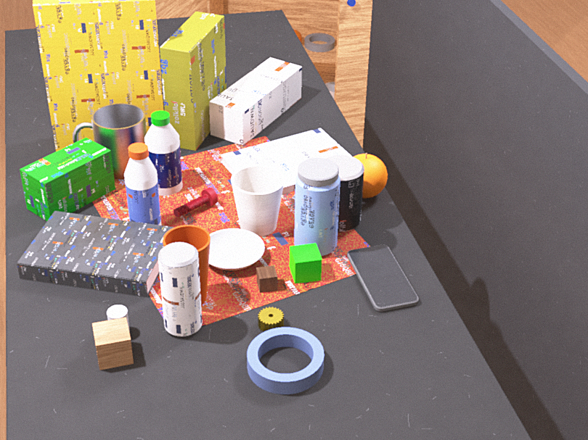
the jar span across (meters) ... 0.07
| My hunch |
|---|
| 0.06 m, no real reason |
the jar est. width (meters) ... 0.07
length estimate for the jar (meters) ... 0.14
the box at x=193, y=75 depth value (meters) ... 1.62
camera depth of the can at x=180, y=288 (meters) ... 1.25
